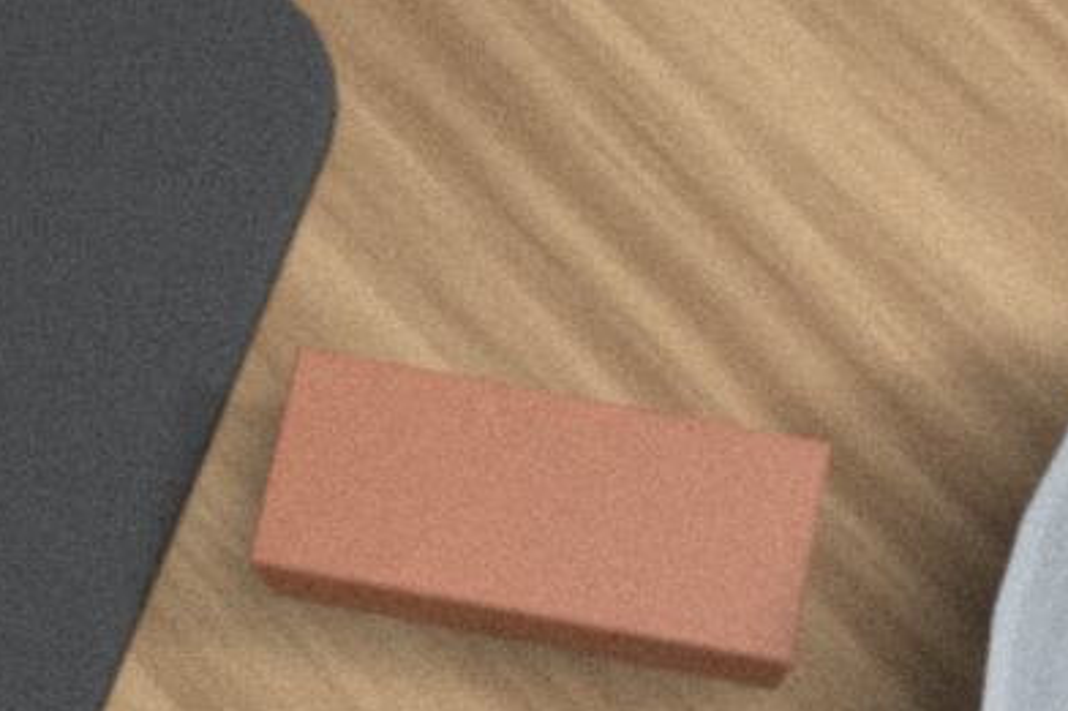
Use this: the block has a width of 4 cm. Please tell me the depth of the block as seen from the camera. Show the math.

Physical span = 4.0 cm, as given
Endpoints: (515, 641), (560, 394)
Span in the image = √((560 − 515)² + (641 − 394)²) = 251 px
Focal length ≈ 1920 px
Distance from the camera = focal length × physical span ÷ span in the image = 1920 × 4.0 ÷ 251 = 30.6 cm
